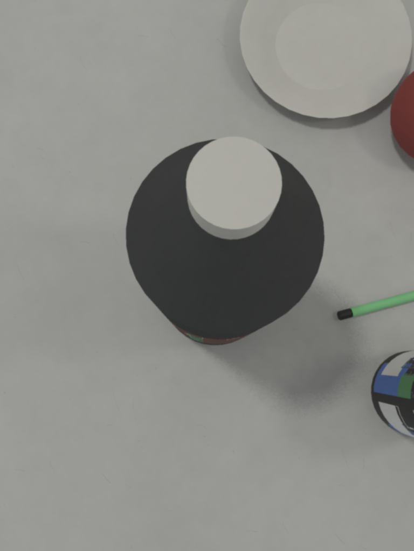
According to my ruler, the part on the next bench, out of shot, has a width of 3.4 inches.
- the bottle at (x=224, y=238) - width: 3.4 inches.
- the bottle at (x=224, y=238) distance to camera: 7.9 inches.
